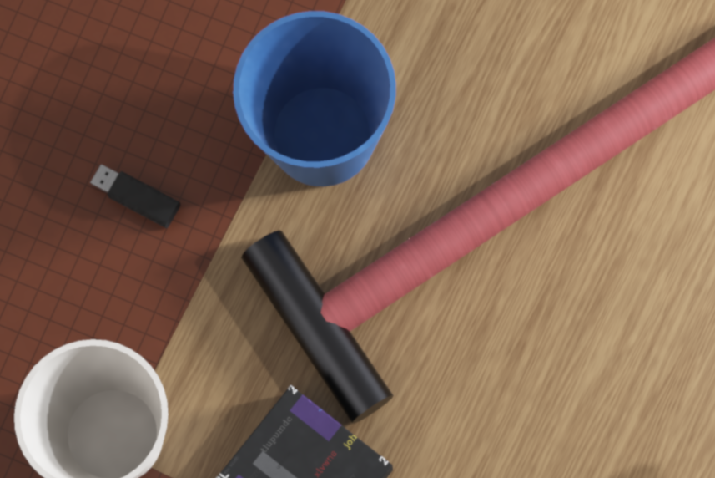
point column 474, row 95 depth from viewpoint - 116 cm
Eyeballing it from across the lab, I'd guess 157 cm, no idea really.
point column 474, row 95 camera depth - 116 cm
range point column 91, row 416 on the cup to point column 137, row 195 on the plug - 12 cm
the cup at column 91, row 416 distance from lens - 112 cm
